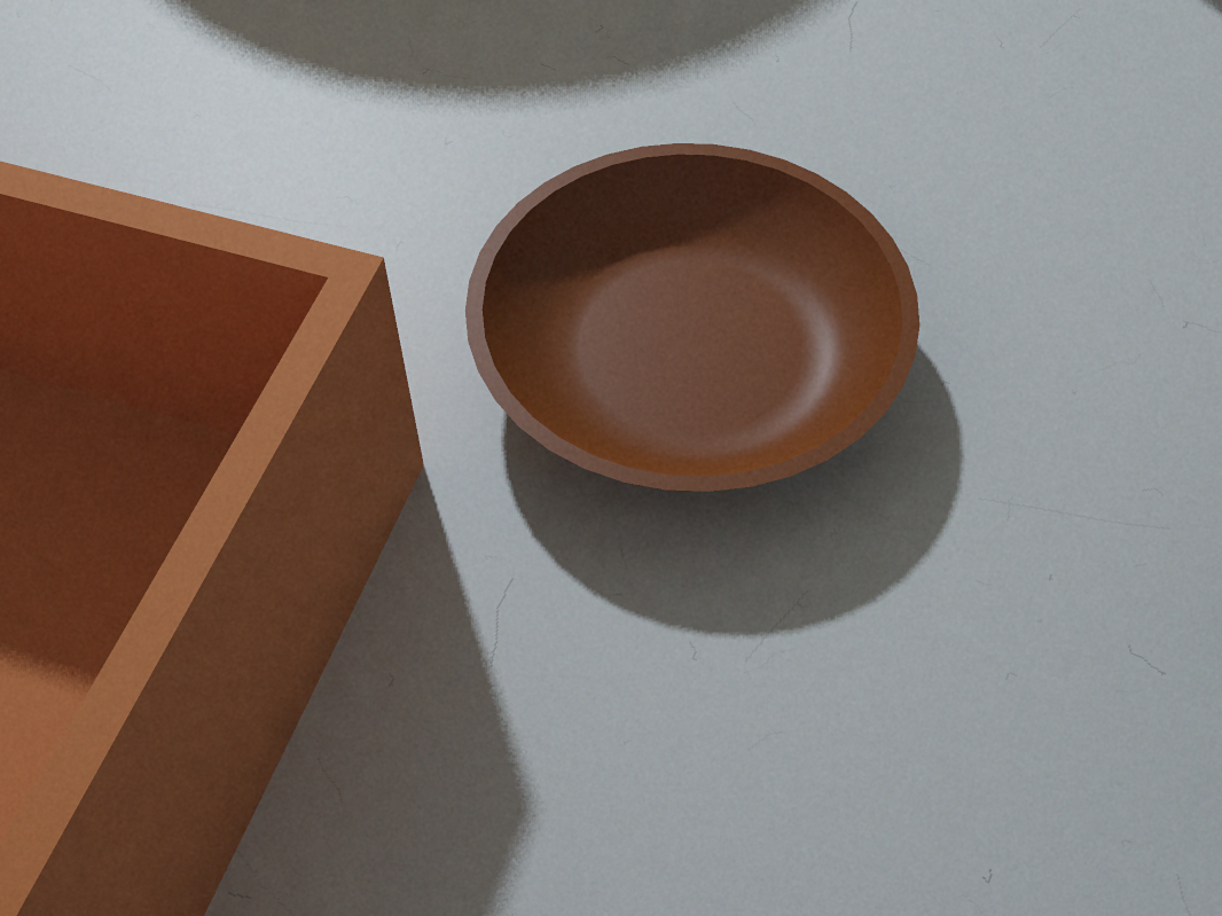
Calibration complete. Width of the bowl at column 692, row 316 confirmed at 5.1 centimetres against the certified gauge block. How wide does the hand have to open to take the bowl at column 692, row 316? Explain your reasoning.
Actual size = 5.1 cm (given)
So the width is 5.1 cm.
